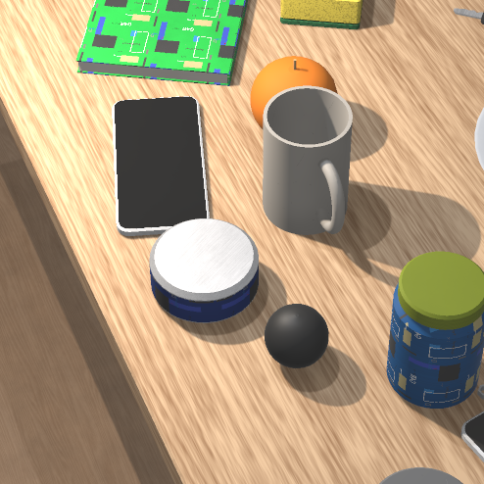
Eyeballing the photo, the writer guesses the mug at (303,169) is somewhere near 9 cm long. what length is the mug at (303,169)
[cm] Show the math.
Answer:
Depth ~ 127.9 cm
Edge pixels: (307, 86), (307, 234)
Span in pixels = 234 - 86 = 148 px
Focal length ~ 1590 px
Physical span = depth * span in pixels / focal length = 127.9 * 148 / 1590 = 11.9 cm
